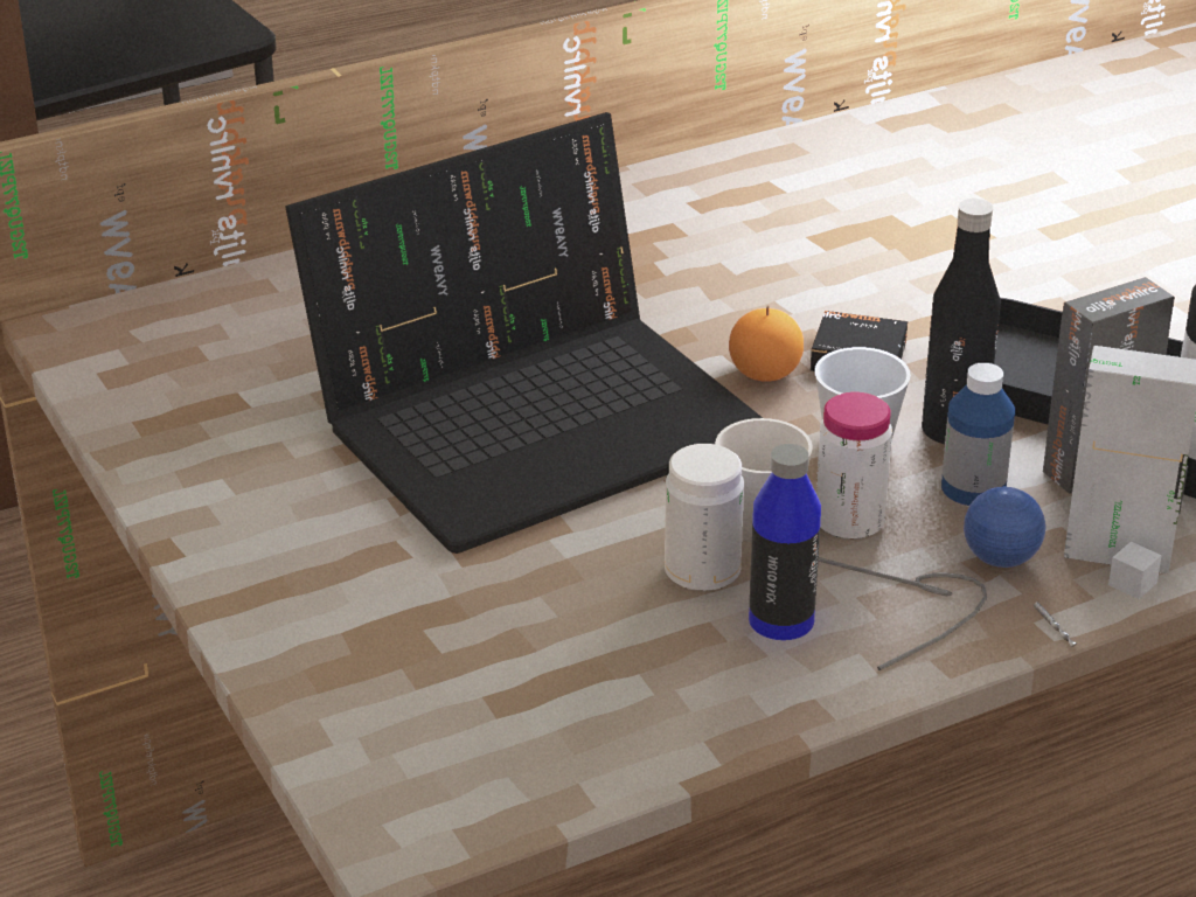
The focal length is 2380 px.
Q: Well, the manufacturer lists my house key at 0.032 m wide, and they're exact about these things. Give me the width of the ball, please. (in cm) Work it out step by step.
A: Depth ≈ 198.6 cm
Opposite edges: (964, 527), (1044, 527)
Apparent span = 1044 − 964 = 80 px
Real span = depth × apparent span ÷ focal length = 198.6 × 80 ÷ 2380 = 6.7 cm
